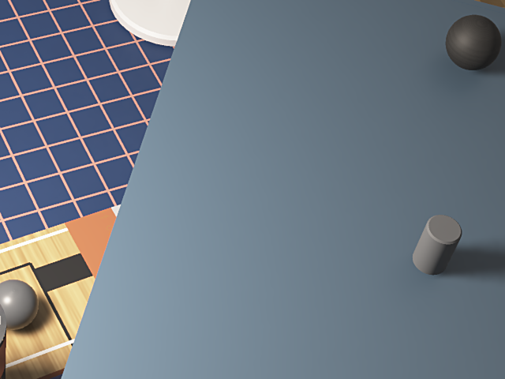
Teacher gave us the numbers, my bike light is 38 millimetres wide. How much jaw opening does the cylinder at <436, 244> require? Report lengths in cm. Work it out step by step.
Distance ≈ 78.1 cm
Opposite edges: (421, 237), (453, 252)
Apparent size = sqrt((453 - 421)^2 + (252 - 237)^2) = 35 px
Focal length ≈ 1260 px
Actual size = distance * apparent size / focal length = 78.1 * 35 / 1260 = 2.2 cm
